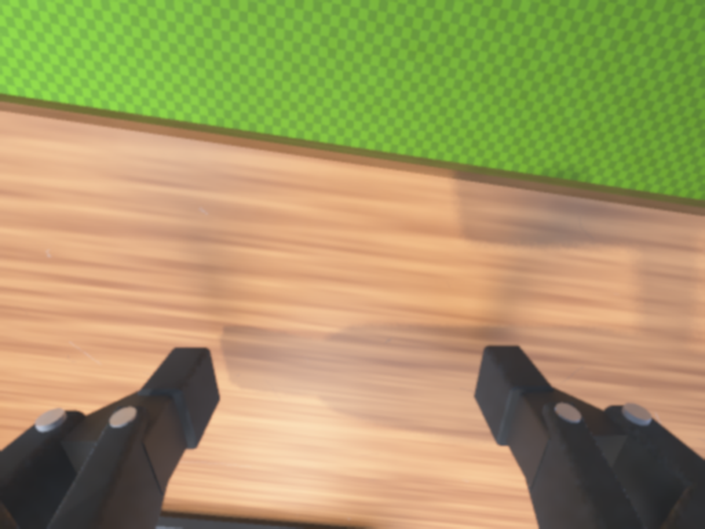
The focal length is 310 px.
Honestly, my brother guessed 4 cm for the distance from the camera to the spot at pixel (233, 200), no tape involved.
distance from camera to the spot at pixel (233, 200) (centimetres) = 8
